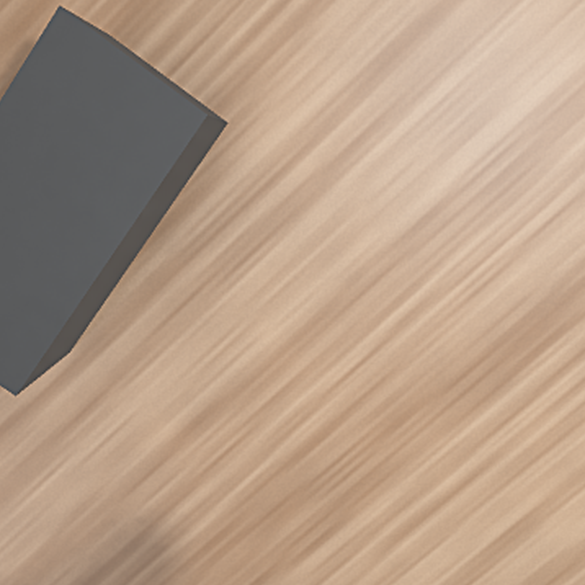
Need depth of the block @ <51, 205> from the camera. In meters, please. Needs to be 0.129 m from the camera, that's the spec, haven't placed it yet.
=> around 0.187 m
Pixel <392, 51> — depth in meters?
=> around 0.222 m
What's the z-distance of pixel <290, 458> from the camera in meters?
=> around 0.244 m
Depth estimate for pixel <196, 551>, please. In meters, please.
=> around 0.25 m
